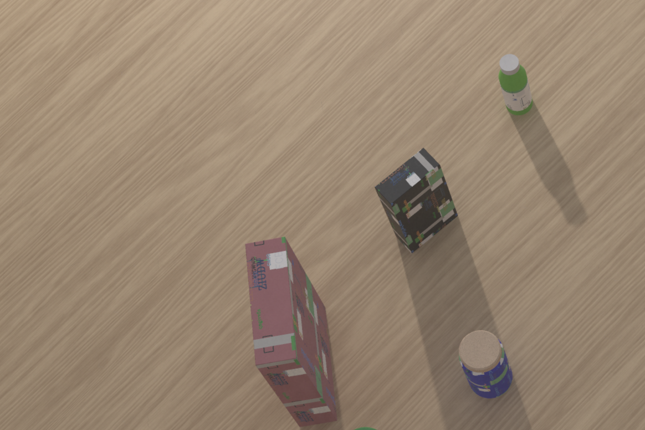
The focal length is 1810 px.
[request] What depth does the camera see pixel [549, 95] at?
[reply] 9.5 feet
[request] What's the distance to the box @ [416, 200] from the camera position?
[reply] 8.9 feet
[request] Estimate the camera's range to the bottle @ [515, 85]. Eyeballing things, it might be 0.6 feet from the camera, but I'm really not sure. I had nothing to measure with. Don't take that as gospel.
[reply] 9.2 feet
